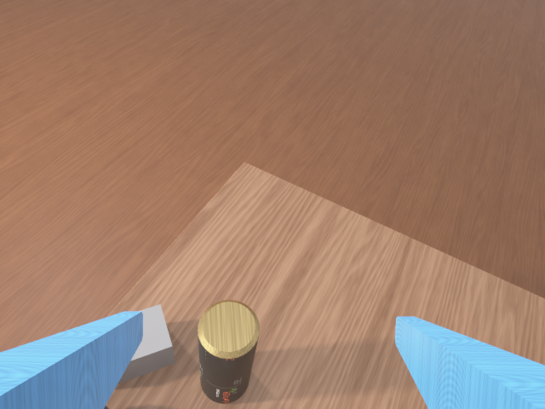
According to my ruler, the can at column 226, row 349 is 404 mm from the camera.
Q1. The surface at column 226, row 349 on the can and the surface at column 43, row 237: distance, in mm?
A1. Straight line: 1617 mm.

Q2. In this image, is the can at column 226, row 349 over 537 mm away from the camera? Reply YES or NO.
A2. NO.

